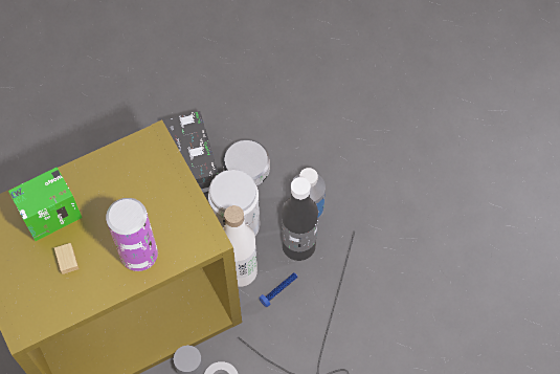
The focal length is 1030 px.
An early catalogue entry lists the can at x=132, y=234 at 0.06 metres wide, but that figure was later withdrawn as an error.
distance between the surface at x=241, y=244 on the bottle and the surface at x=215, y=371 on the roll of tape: 0.22 metres
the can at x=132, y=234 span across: 0.05 metres
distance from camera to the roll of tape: 1.71 metres
